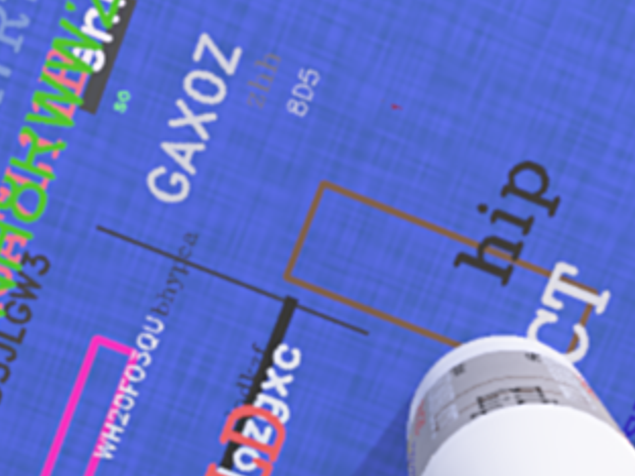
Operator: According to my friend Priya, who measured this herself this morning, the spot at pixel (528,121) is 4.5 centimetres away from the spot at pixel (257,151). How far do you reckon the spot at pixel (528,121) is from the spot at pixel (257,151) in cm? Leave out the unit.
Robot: 4.5
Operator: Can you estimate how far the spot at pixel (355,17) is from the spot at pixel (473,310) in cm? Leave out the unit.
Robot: 5.2
